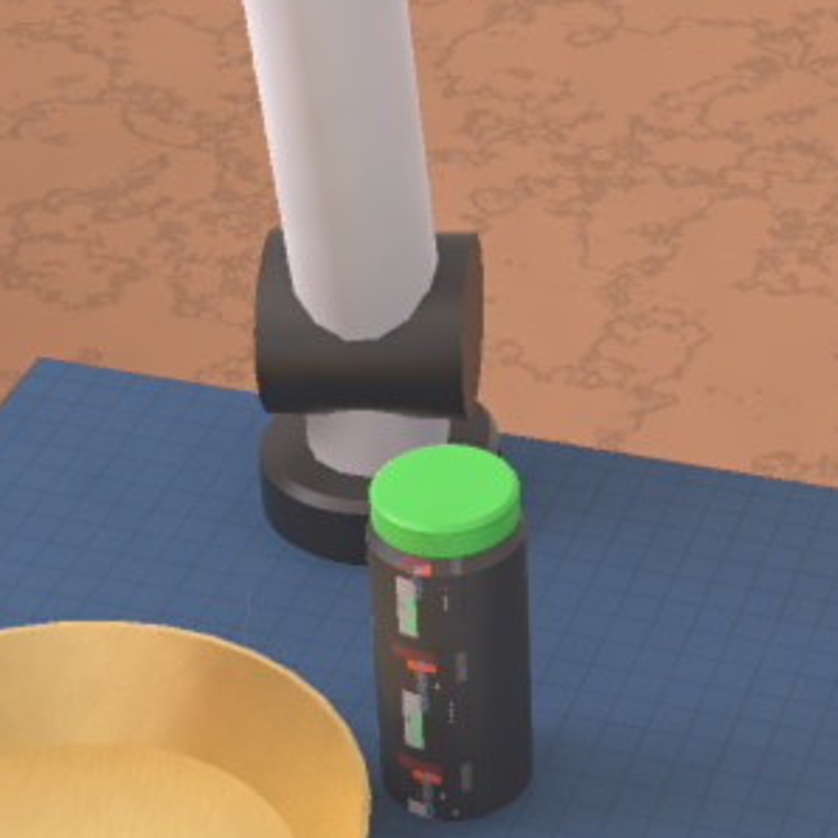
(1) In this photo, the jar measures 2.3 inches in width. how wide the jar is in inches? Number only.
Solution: 2.3
